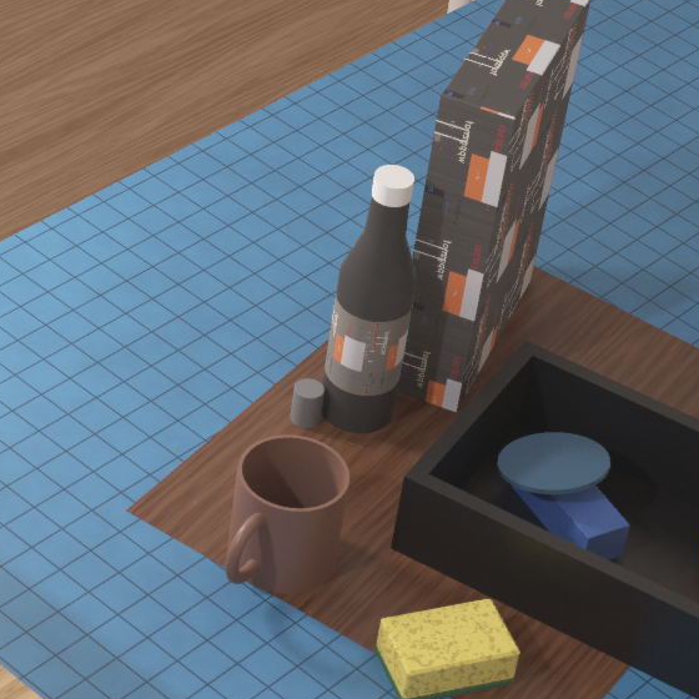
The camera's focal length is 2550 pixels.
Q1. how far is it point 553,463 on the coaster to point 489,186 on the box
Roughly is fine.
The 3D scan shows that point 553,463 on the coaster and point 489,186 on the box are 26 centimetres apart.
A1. 26 centimetres

